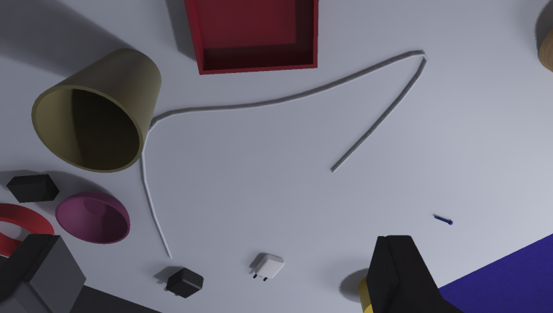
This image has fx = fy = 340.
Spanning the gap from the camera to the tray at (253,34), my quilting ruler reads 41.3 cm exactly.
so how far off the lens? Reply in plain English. It's 41.3 cm away.
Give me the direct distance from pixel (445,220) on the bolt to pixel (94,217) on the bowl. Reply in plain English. 64.5 cm
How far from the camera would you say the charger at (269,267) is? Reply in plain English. It's 69.1 cm away.
